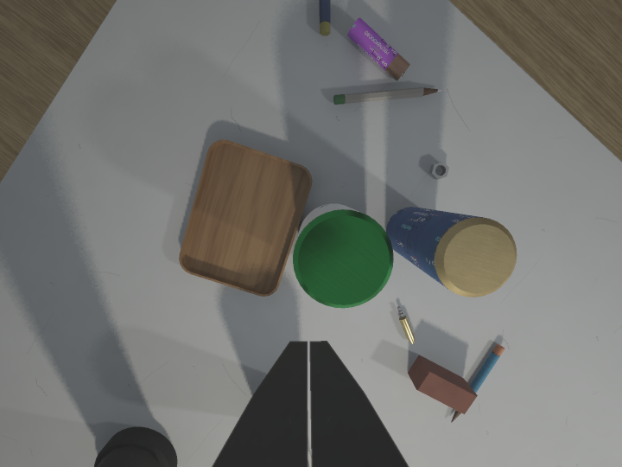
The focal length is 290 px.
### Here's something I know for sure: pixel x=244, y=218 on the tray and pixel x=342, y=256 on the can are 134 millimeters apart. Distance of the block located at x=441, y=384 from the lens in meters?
0.289 metres.

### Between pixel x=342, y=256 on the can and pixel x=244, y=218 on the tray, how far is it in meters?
0.134 metres.

